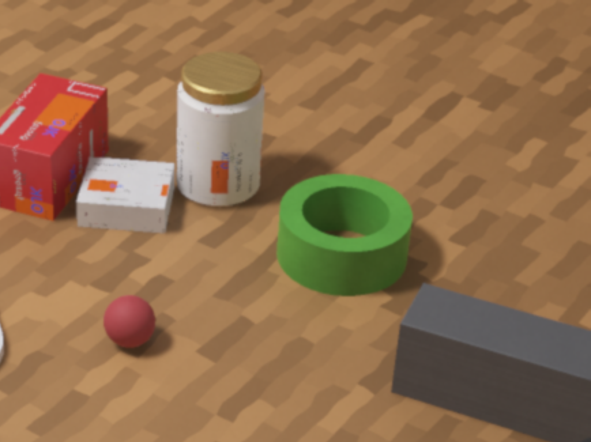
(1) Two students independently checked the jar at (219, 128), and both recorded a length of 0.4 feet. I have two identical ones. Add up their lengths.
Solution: 0.8 feet.
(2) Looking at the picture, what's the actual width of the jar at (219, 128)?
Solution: 0.2 feet.
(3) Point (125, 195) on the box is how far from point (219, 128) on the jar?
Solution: 0.3 feet.
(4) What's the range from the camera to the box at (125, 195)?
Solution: 4.1 feet.
